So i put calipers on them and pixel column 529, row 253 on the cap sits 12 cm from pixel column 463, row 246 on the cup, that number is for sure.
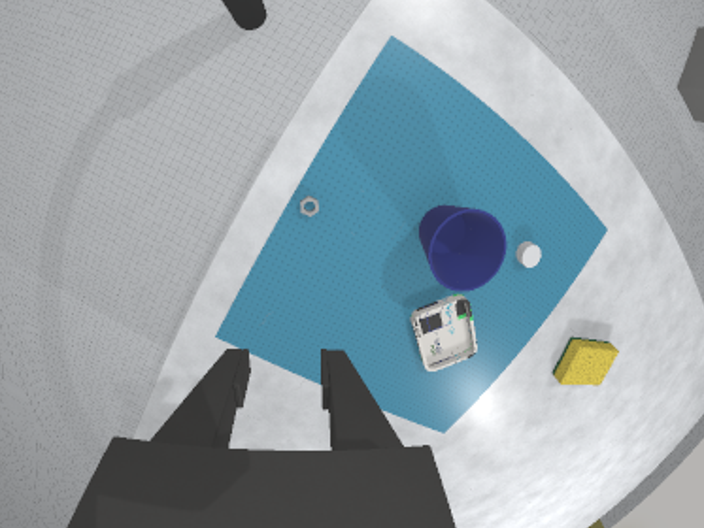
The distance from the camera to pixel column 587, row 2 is 113 cm.
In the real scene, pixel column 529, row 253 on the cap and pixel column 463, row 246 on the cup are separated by 12 cm, point to point.
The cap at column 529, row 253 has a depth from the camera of 55 cm.
